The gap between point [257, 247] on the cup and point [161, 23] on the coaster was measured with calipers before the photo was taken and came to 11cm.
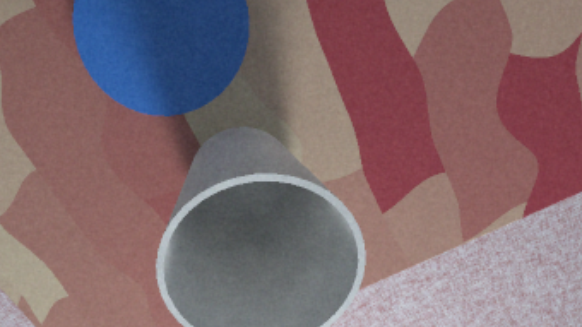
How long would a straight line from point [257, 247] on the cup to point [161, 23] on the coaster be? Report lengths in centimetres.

11cm

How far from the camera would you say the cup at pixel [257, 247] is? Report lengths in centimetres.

24cm

